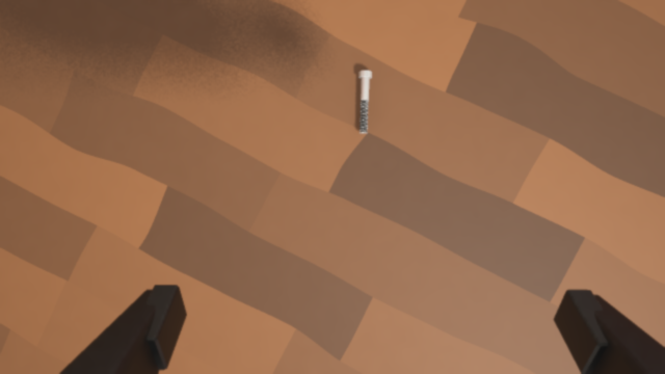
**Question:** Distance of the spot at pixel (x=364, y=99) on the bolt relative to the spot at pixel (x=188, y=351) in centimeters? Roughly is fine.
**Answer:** about 19 centimeters

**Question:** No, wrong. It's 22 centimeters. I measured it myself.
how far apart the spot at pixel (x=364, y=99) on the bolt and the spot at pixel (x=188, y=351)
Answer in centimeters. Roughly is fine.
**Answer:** 22 centimeters

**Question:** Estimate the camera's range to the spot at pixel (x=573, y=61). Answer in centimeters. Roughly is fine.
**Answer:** about 28 centimeters

